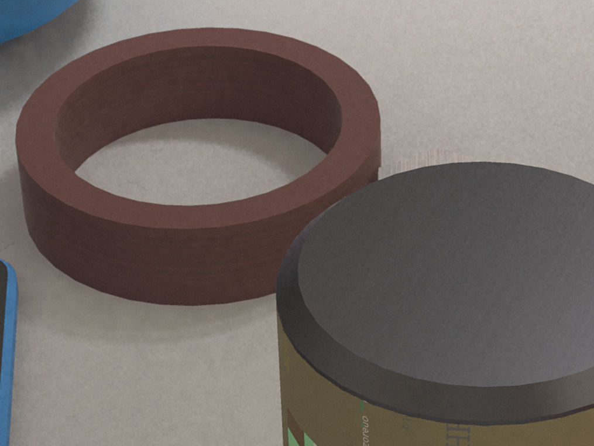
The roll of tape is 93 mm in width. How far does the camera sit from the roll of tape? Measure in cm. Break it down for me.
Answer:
Physical size = 9.3 cm, as given
Edges: (20, 177), (380, 155)
Size in the image = √((380 - 20)² + (177 - 155)²) = 361 px
Focal length ≈ 2280 px
Distance from the camera = focal length · physical size / size in the image = 2280 · 9.3 / 361 = 58.7 cm
